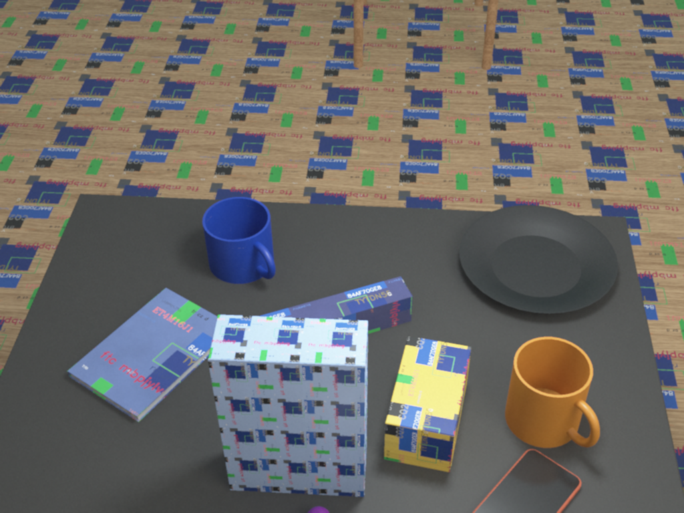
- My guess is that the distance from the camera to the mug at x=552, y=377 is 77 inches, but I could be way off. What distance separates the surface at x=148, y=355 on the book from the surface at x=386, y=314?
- 11.7 inches
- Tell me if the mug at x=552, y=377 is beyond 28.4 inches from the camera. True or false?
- True
